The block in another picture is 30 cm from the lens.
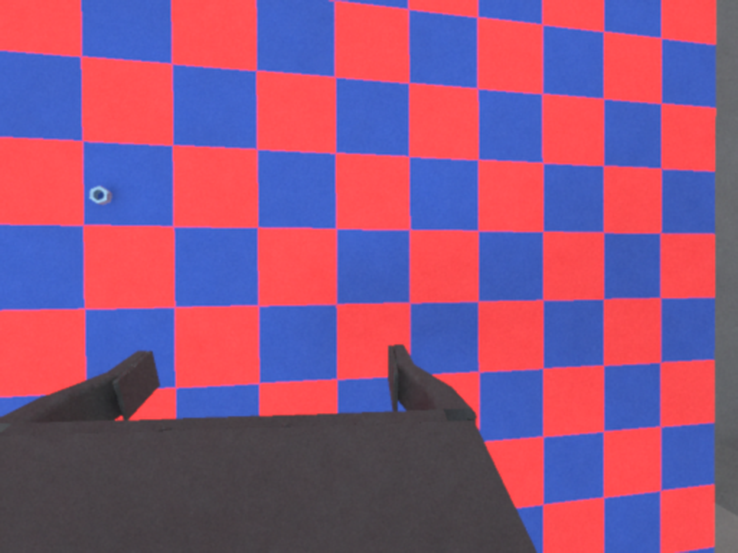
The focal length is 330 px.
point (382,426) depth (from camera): 9 cm
